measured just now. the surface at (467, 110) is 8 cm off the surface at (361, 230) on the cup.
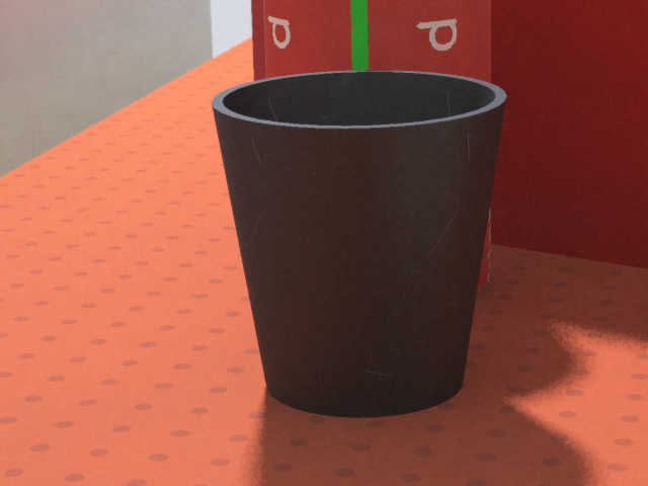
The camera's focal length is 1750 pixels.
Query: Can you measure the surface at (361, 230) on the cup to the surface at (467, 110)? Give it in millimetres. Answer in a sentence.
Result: I get 80 mm.
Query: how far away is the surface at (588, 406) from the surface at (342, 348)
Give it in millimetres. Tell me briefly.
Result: 86 mm
